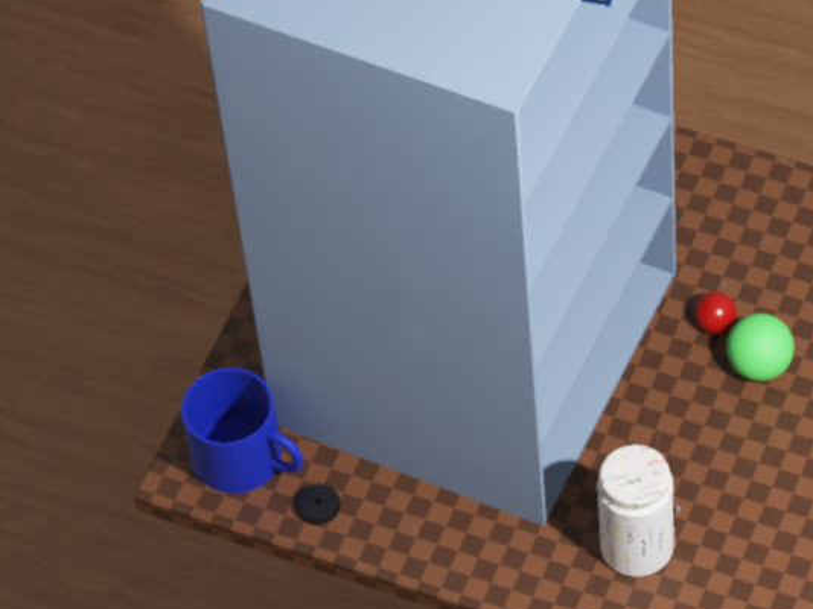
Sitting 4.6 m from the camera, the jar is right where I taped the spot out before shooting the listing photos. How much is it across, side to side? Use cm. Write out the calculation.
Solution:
Depth ≈ 460.0 cm (as stated)
Endpoints: (599, 510), (672, 510)
Size in pixels = 672 − 599 = 73 px
Focal length ≈ 4000 px
True size = depth × size in pixels / focal length = 460.0 × 73 / 4000 = 8.4 cm
